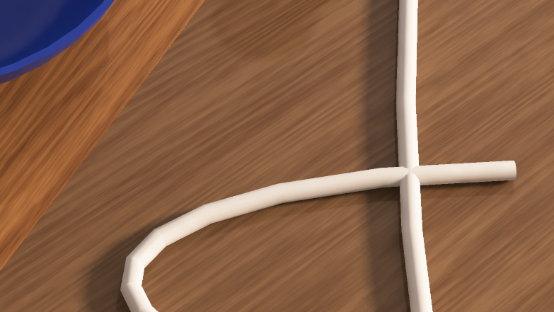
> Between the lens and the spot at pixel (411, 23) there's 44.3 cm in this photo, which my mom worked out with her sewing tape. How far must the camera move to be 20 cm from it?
24.3 cm.
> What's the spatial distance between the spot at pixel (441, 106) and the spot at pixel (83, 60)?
Approximately 11.5 cm.
